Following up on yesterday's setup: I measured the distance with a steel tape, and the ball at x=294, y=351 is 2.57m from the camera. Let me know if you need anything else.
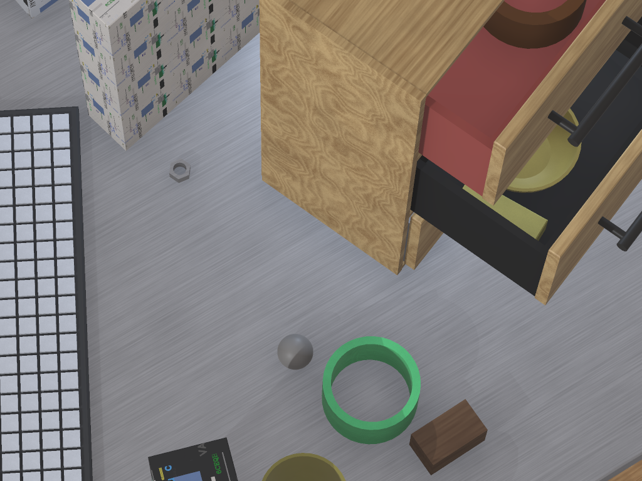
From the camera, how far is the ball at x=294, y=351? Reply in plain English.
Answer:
That's given as 2.57m.
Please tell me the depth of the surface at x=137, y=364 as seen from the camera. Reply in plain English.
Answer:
2.6m.
